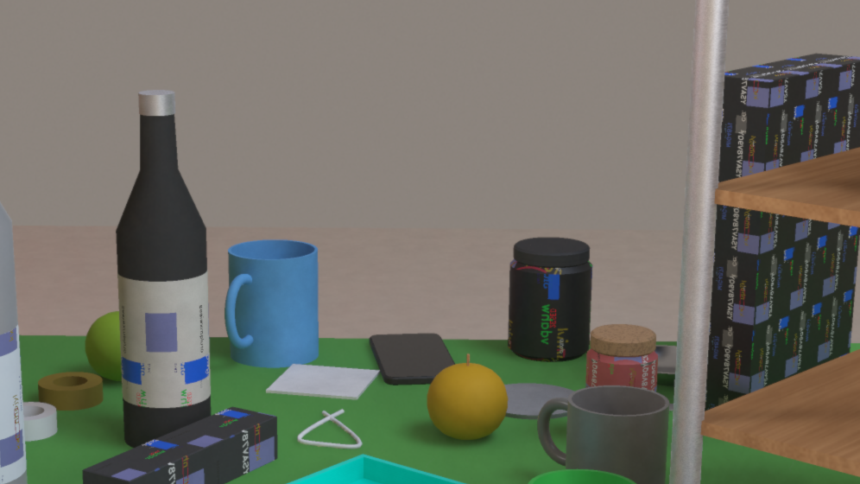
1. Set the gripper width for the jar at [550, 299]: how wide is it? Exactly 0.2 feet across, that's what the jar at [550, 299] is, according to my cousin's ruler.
0.2 feet
